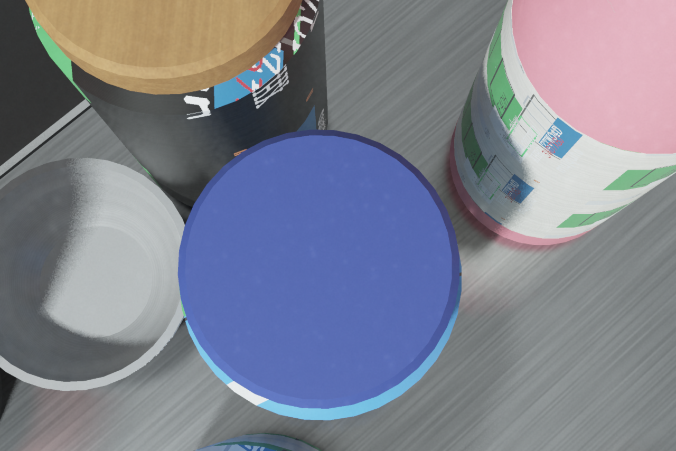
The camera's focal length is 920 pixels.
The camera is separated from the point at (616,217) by 35.4 centimeters.
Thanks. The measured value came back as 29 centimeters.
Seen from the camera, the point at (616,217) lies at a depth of 29 centimeters.
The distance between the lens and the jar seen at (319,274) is 17.1 centimeters.
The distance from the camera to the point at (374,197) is 17.4 centimeters.
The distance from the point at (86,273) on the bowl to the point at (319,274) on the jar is 13.5 centimeters.
